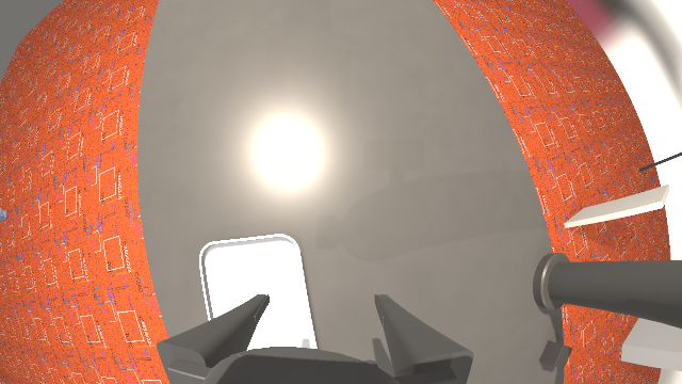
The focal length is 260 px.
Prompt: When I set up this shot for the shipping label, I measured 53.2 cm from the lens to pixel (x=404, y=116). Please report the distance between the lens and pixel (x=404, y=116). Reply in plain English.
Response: It's 53.2 cm away.

